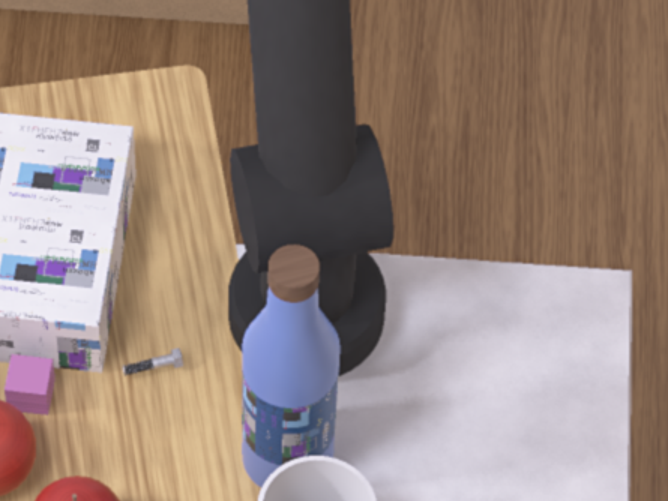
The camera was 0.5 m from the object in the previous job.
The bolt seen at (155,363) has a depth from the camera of 1.9 m.
